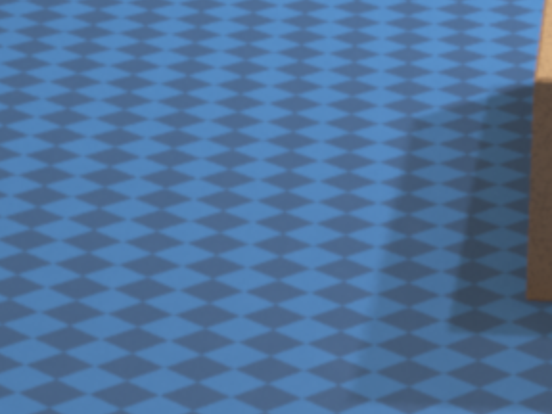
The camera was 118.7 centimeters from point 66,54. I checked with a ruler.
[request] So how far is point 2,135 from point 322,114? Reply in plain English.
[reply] It comes to 10.9 centimeters.
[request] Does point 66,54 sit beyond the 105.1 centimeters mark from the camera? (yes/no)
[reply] Yes
